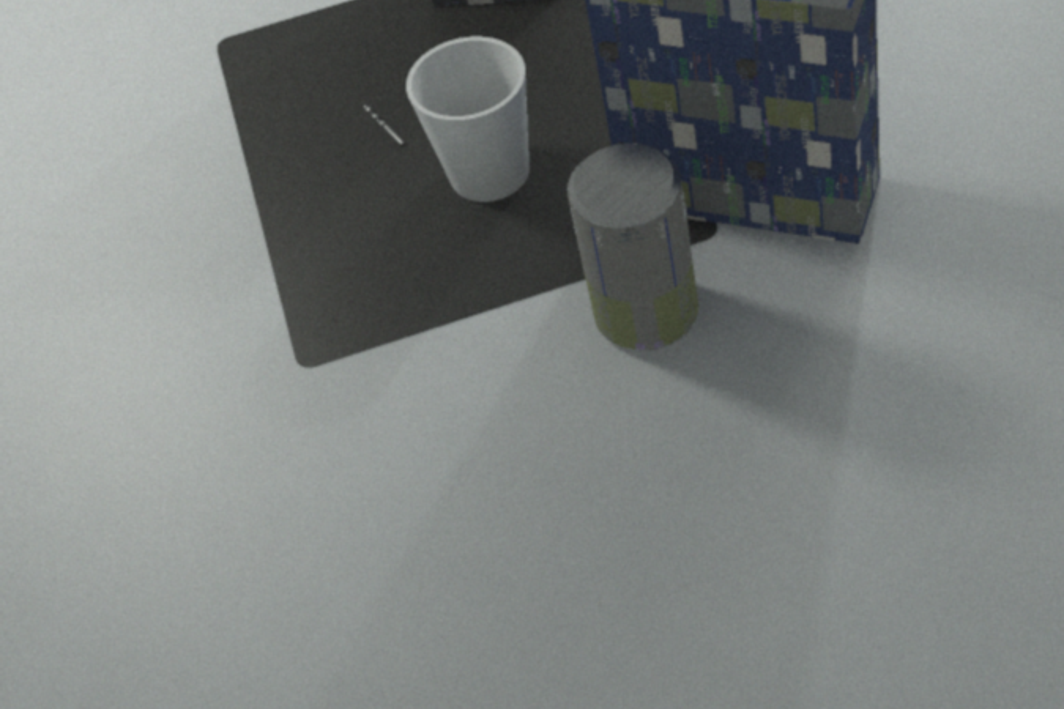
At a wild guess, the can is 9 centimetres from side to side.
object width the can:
6.3 centimetres.
